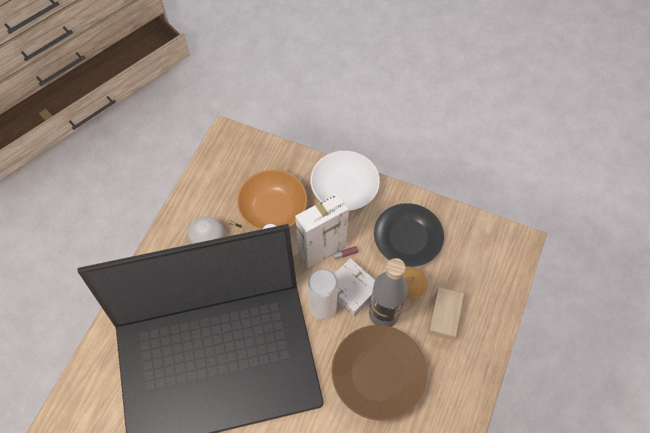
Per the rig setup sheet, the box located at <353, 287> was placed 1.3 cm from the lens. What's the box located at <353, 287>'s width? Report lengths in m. 0.08 m
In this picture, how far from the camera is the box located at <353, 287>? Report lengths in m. That 1.3 cm doesn't fit this picture. I'd estimate 1.27 m.
